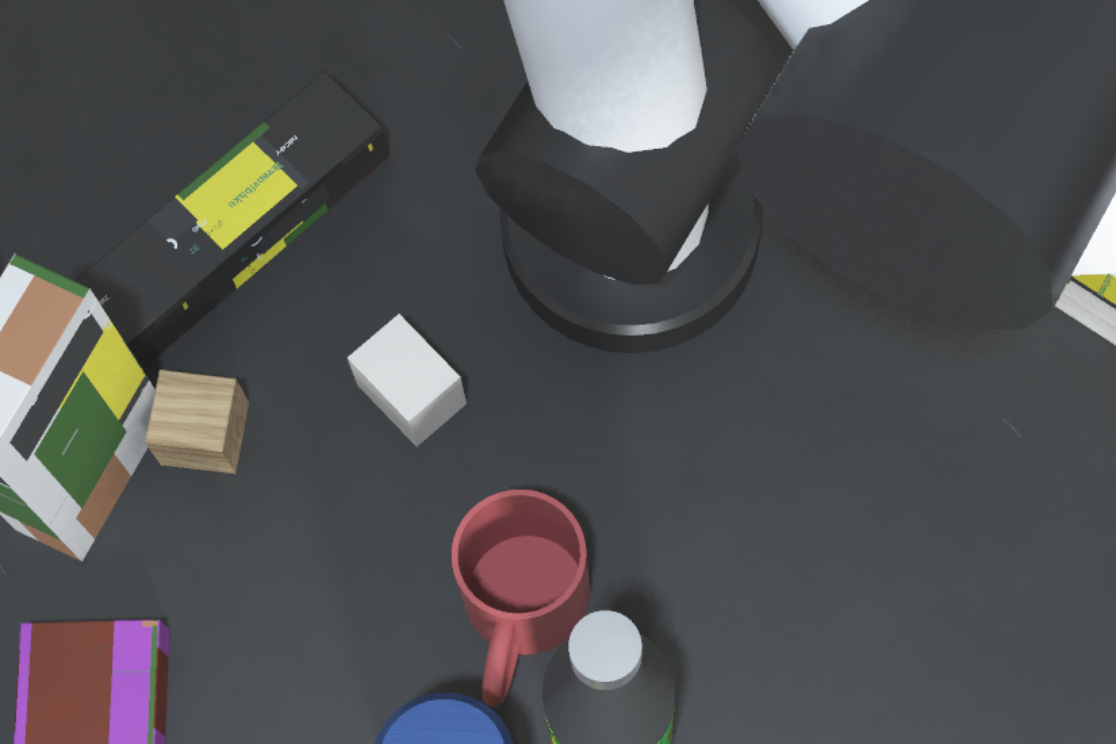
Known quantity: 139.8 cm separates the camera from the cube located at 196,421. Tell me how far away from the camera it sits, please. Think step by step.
Distance = 139.8 cm (given)
So the depth is 139.8 cm.
